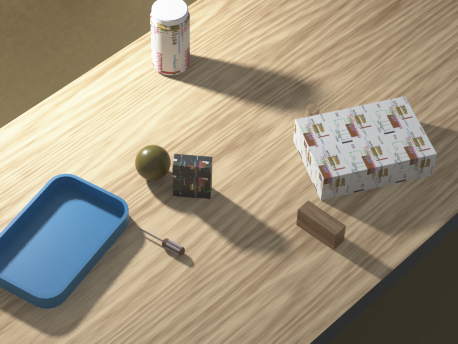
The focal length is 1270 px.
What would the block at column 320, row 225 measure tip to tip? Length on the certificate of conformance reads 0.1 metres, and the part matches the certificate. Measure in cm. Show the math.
Actual span ≈ 10.0 cm (your figure)
Answer: 10.0 cm
